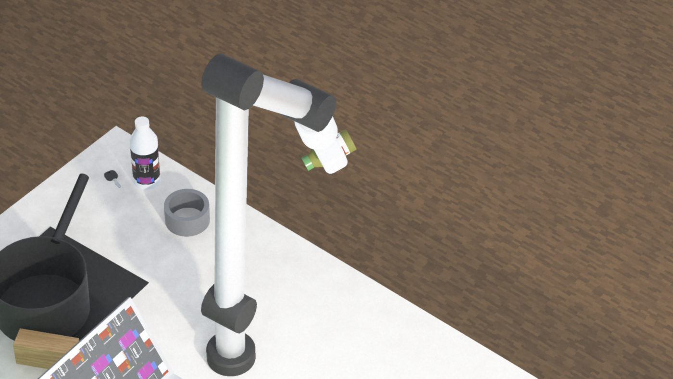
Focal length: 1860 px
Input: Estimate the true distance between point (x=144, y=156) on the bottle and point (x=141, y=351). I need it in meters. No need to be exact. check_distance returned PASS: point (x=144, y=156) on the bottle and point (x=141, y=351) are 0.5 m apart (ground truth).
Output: 0.5
